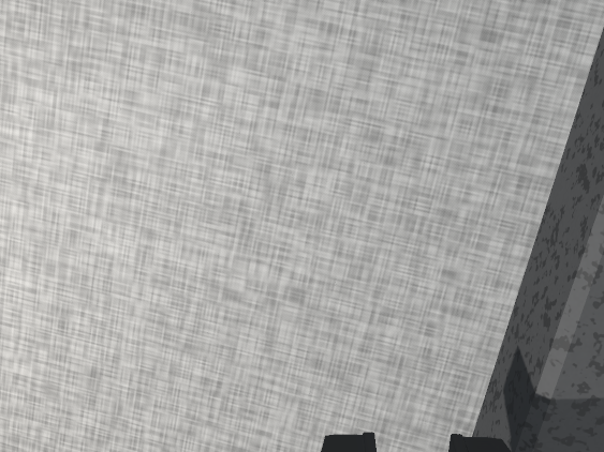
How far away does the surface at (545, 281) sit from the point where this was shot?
10.6 cm.
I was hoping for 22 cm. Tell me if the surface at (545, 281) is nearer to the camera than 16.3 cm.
Yes.
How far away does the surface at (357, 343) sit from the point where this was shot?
76.1 cm.
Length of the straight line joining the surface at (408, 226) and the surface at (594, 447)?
62.6 cm.
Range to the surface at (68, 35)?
72.5 cm.
